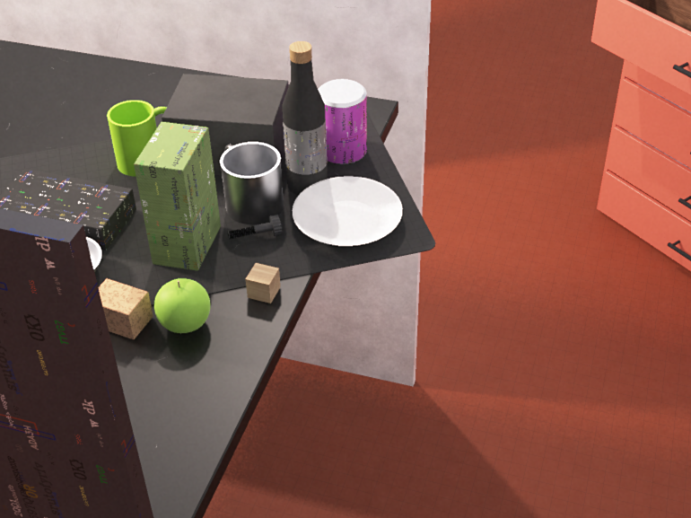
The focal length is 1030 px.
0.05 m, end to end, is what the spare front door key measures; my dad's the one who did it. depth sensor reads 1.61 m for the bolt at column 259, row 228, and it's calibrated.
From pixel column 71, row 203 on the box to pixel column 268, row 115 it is 0.35 m.
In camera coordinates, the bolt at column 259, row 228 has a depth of 1.61 m.
